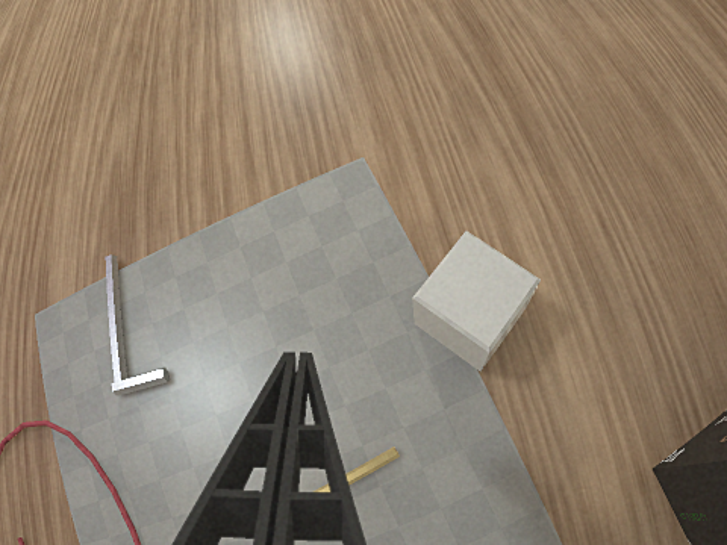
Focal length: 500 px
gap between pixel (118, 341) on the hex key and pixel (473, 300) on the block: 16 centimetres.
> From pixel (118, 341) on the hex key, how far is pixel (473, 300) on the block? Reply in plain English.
A straight line from pixel (118, 341) on the hex key to pixel (473, 300) on the block would be 16 centimetres long.
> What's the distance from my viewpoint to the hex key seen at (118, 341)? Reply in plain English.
The hex key seen at (118, 341) is at a depth of 21.5 centimetres.
